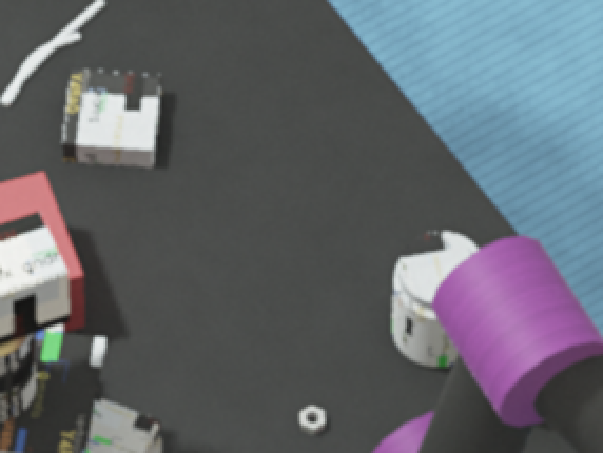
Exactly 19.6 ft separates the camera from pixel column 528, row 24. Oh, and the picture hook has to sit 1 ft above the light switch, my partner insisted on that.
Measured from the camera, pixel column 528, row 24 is 19.6 ft away.
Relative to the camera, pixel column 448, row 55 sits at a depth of 19.5 ft.
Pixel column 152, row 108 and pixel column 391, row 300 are 0.9 ft apart.
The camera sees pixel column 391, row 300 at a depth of 15.6 ft.
